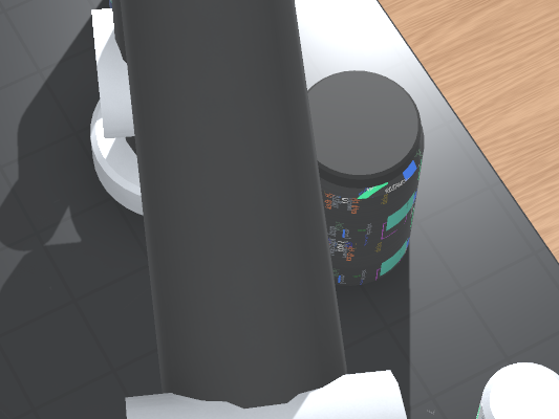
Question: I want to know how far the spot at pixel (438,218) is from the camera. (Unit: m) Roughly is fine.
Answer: 1.41 m

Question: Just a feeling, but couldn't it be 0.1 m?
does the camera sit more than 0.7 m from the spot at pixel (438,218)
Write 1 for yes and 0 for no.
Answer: 1

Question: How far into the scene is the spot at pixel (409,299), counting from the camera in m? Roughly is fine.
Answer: 1.38 m

